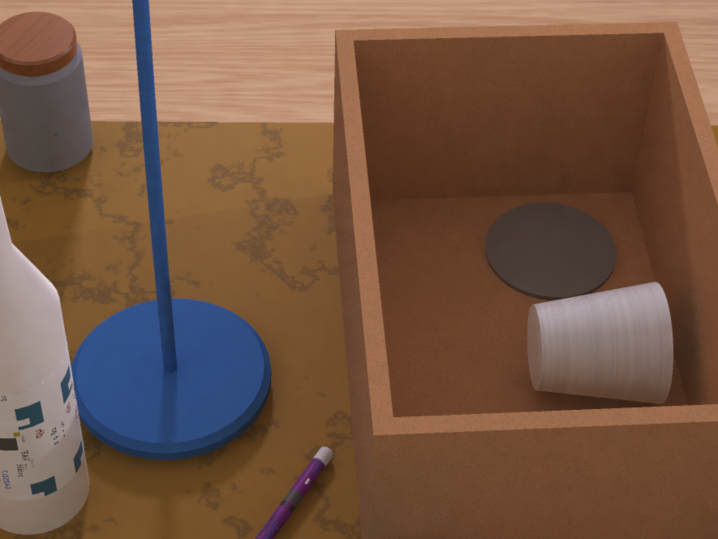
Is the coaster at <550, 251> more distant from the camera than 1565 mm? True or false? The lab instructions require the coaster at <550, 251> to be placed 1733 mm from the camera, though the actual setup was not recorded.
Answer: False.
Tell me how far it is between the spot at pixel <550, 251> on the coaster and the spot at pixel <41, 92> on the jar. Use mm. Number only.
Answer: 421
